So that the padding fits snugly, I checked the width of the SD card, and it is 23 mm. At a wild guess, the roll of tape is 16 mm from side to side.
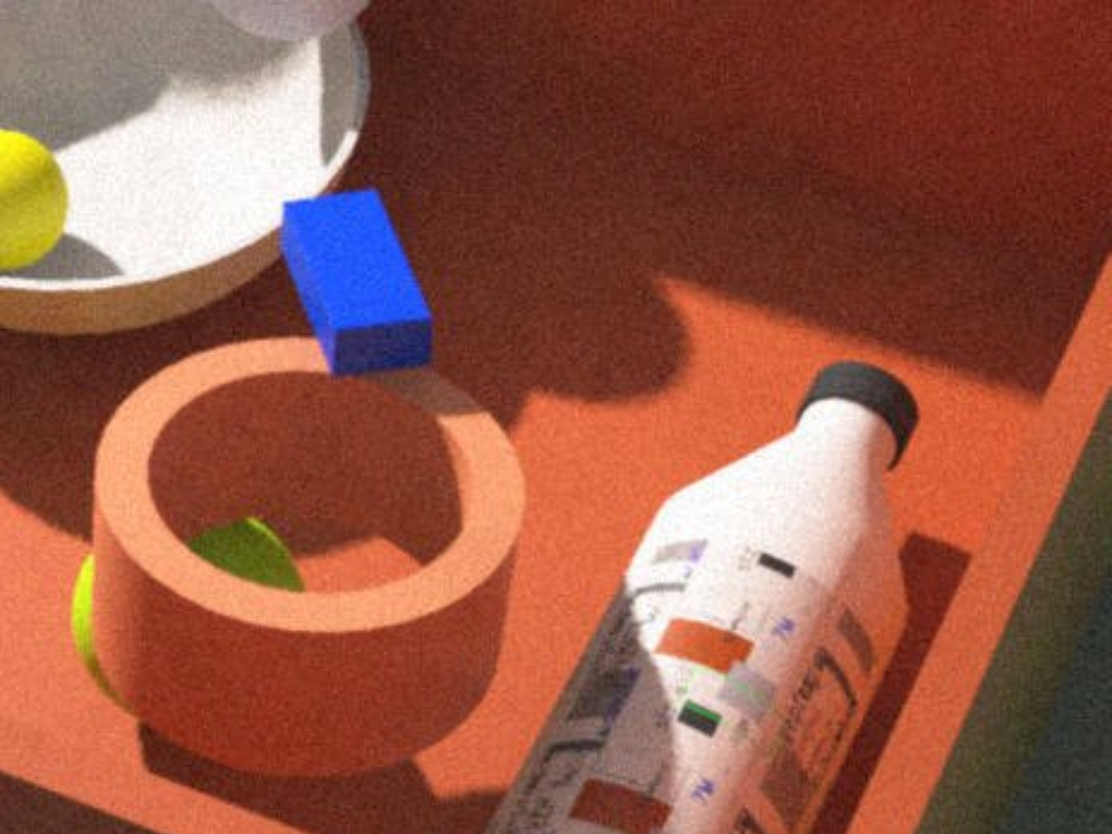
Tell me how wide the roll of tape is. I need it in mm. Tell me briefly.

Looks like 96 mm.

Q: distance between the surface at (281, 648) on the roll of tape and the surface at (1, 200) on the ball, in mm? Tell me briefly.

Just about 243 mm.

